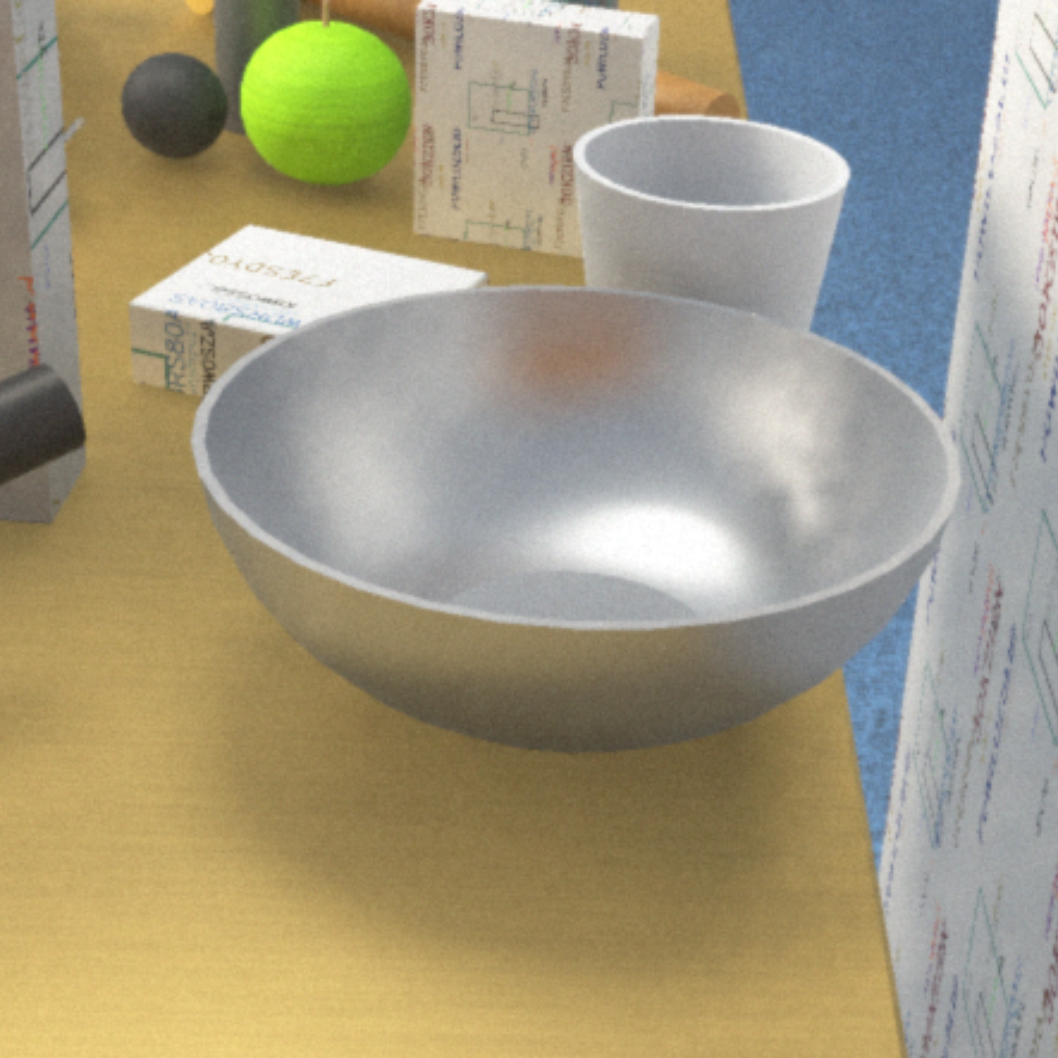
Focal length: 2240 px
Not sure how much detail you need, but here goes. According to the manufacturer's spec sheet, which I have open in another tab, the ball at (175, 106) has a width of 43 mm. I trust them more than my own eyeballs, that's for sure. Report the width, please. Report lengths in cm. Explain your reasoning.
Actual size = 4.3 cm (as stated)
So the width is 4.3 cm.
